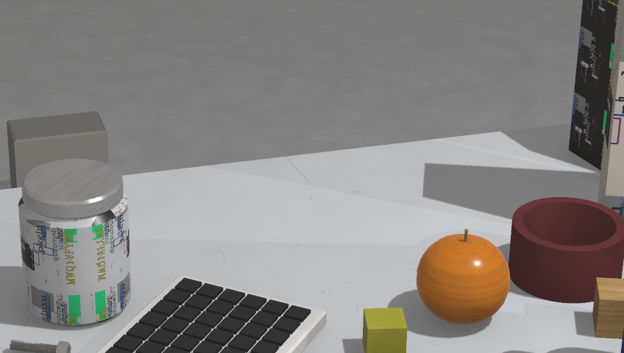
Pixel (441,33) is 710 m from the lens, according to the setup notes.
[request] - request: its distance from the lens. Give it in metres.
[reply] I think there's been a mix-up: it looks like 4 m, not 710 m.
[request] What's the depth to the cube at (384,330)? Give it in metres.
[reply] 1.29 m.
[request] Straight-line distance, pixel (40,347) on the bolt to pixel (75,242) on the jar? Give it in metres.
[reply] 0.08 m.
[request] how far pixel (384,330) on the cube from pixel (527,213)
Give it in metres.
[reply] 0.2 m.
